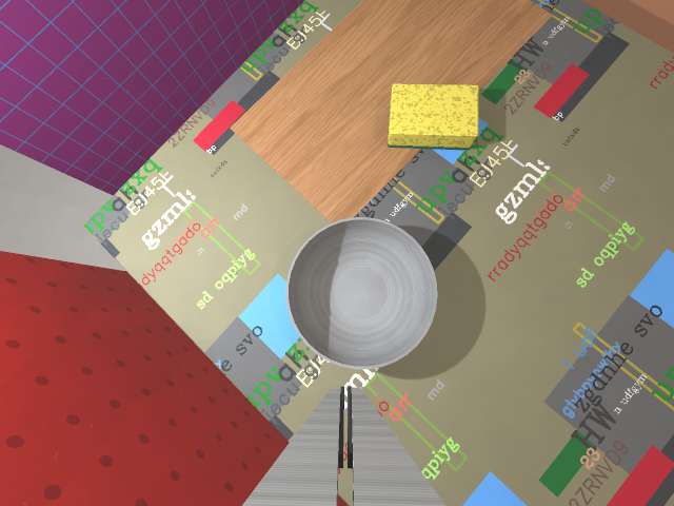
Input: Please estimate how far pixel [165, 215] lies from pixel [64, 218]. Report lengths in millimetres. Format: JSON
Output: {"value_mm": 1355}
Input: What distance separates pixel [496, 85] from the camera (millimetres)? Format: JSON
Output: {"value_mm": 453}
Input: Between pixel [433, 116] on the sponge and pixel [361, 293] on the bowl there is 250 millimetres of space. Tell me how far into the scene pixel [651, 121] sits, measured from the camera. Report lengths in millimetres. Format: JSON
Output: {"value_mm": 432}
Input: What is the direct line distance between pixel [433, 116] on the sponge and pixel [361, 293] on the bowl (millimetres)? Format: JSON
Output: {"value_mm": 250}
